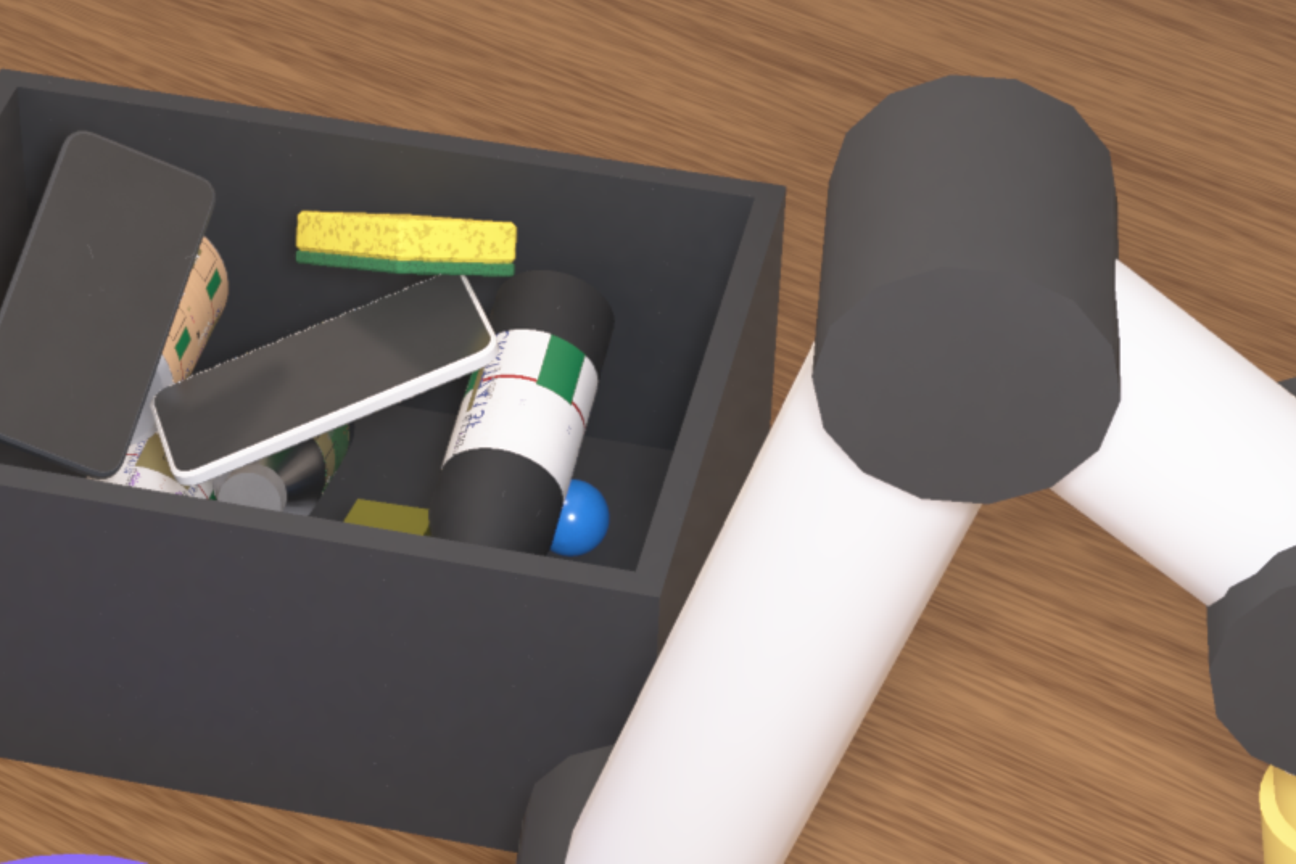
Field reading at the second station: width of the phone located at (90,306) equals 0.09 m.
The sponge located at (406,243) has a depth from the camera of 1.99 m.
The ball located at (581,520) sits 2.09 m from the camera.
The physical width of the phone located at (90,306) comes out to 0.09 m.
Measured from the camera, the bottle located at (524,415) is 2.02 m away.
